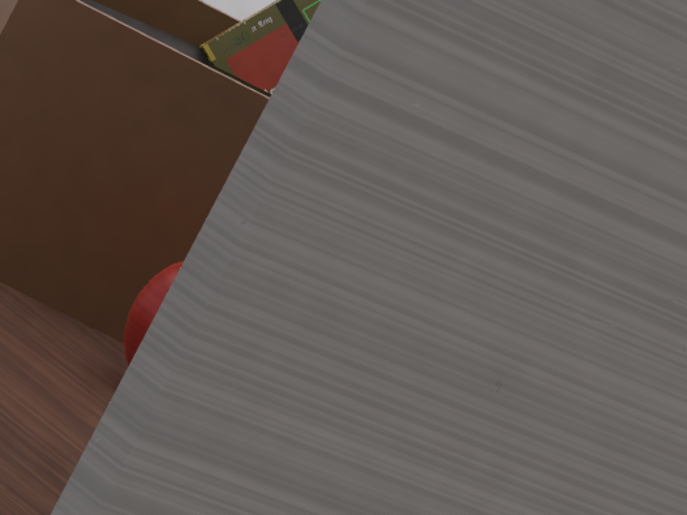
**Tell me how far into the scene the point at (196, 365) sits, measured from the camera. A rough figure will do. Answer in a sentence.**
Seen from the camera, the point at (196, 365) lies at a depth of 1.8 m.

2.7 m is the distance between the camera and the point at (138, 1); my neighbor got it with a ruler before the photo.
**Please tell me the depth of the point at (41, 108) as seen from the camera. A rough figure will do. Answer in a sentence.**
The distance from the camera to the point at (41, 108) is 2.4 m.

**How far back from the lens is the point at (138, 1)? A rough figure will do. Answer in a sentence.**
Relative to the camera, the point at (138, 1) sits at a depth of 2.7 m.

